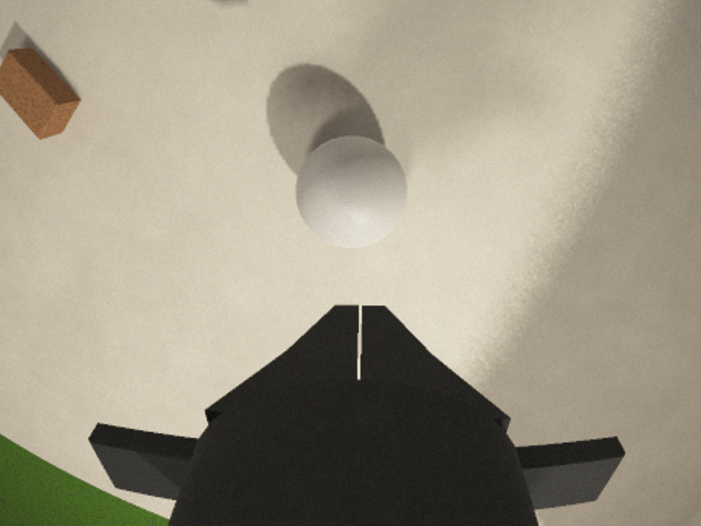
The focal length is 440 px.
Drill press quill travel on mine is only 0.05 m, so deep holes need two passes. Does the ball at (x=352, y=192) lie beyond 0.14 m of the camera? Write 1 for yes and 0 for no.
1

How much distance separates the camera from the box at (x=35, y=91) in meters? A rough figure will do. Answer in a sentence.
I'd say 0.21 m.

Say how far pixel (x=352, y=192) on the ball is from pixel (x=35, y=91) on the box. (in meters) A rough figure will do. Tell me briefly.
Just about 0.21 m.

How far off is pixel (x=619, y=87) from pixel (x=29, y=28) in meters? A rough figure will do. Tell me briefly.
Roughly 0.38 m.

